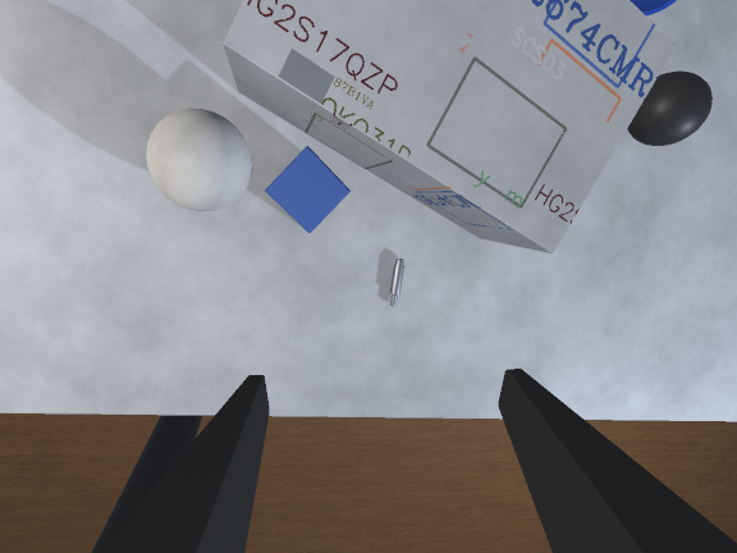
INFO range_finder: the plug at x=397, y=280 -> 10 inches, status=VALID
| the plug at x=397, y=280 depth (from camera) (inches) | 10 |
